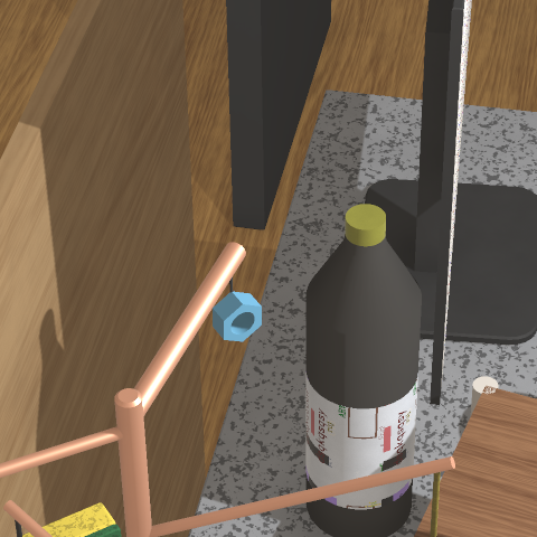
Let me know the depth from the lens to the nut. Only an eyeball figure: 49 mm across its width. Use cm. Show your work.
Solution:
Physical size ≈ 2.9 cm
Edge pixels: (218, 333), (255, 300)
Apparent size = √((255 - 218)² + (333 - 300)²) = 50 px
Focal length ≈ 2040 px
Depth = focal length × physical size / apparent size = 2040 × 2.9 / 50 = 118.3 cm
